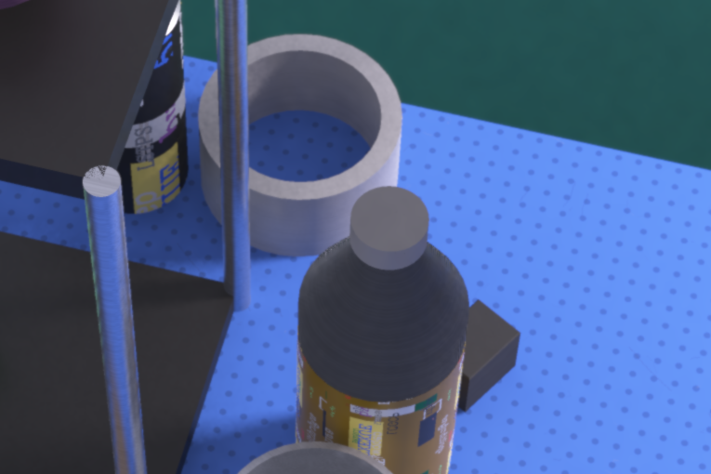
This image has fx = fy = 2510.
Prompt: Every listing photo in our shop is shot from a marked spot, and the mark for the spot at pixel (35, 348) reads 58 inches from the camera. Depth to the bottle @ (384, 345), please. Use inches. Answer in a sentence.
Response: The depth is 50 inches.

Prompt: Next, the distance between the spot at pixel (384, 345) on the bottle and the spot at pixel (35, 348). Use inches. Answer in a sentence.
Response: It comes to 11.3 inches.

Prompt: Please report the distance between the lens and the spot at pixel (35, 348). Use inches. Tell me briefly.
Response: Depth: 58 inches.

